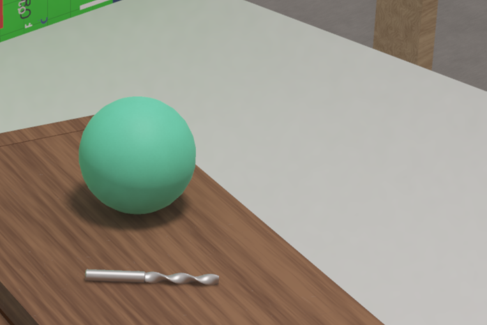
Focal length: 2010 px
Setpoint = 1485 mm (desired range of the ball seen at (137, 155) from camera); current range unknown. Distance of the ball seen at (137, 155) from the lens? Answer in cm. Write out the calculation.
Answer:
Actual size ≈ 6.6 cm
Edge pixels: (96, 113), (178, 196)
Apparent size = √((178 − 96)² + (196 − 113)²) = 117 px
Distance from the camera = focal length × actual size ÷ apparent size = 2010 × 6.6 ÷ 117 = 113.4 cm
